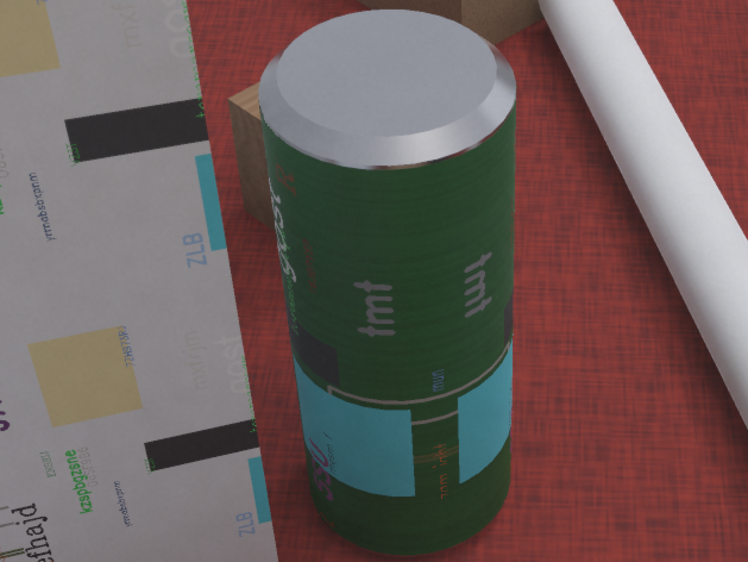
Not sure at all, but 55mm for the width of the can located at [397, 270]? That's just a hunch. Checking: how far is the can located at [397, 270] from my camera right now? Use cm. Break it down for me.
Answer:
Real span ≈ 5.1 cm
Endpoints: (283, 283), (513, 283)
Span in the image = 513 - 283 = 230 px
Focal length ≈ 1480 px
Distance = focal length * real span / span in the image = 1480 * 5.1 / 230 = 32.8 cm
